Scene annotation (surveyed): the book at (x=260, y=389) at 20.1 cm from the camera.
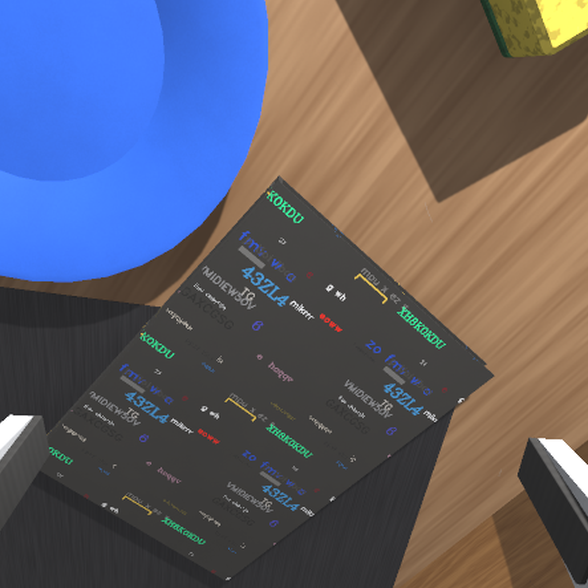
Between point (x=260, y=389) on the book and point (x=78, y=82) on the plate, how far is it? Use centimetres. 13.2
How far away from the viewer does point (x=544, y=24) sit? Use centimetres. 12.7
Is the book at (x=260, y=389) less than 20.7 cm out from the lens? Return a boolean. true
